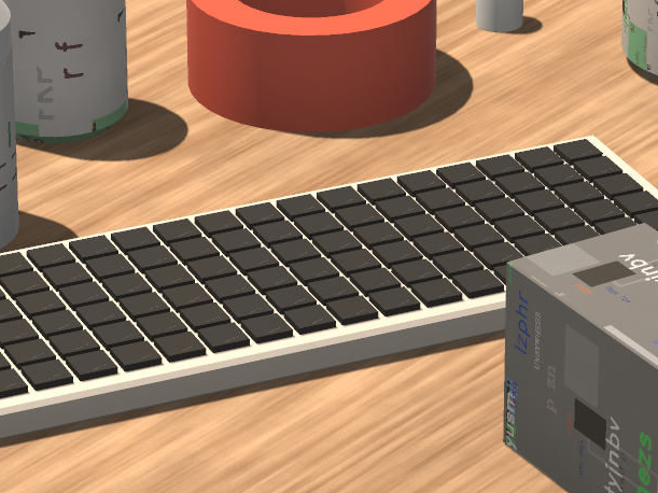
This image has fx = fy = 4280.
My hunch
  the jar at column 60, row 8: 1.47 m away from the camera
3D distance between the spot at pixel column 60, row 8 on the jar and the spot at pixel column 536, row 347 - 0.35 m
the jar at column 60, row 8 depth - 1.89 m
